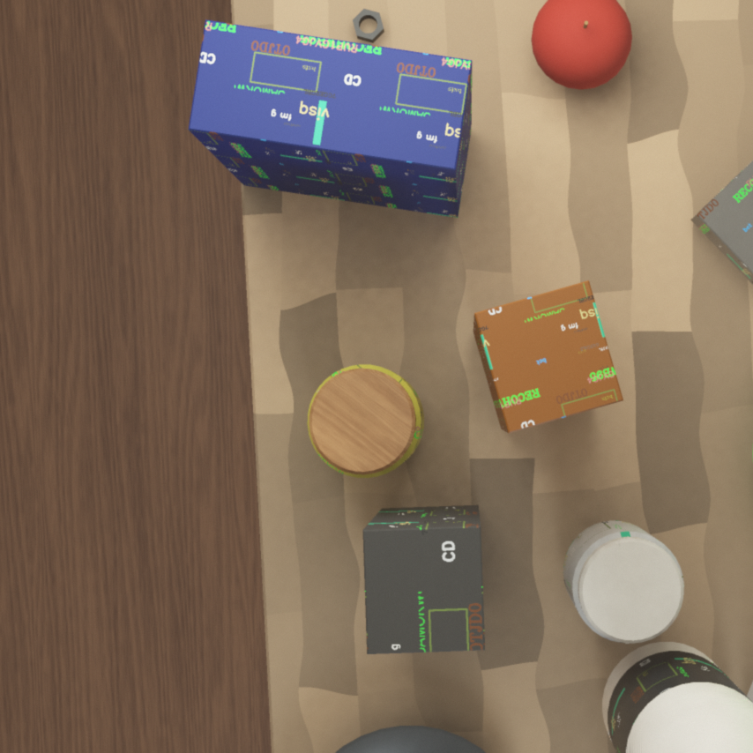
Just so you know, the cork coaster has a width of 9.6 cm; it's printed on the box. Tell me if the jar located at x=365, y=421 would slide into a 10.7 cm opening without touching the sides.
Yep.
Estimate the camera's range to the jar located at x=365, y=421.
94.2 cm.
